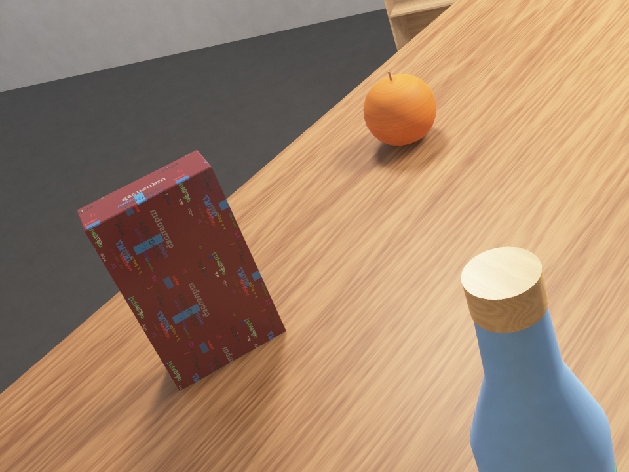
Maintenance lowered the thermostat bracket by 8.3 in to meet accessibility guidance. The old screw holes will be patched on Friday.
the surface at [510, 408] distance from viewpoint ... 12.4 in
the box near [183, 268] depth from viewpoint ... 23.8 in
